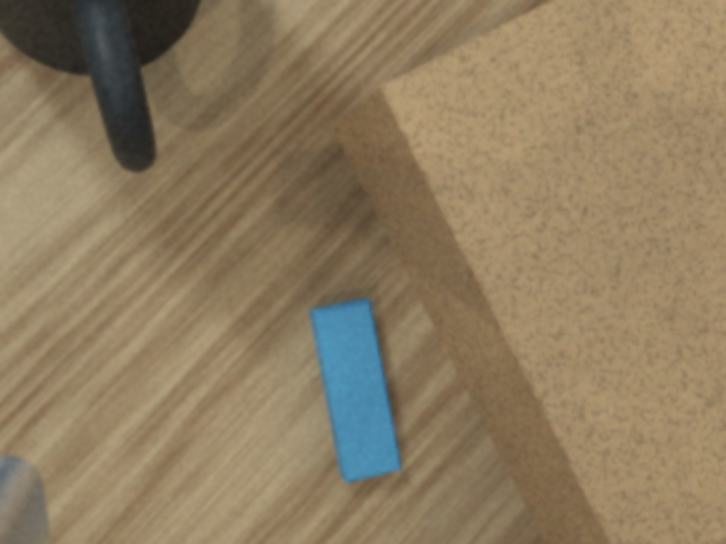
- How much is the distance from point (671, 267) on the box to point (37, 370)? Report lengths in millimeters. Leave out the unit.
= 180
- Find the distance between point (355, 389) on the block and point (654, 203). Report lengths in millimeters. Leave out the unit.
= 100
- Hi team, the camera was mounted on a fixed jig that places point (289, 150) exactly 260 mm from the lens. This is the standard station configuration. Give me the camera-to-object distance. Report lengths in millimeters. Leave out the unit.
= 260
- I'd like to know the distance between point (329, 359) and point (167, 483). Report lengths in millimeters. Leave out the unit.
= 62
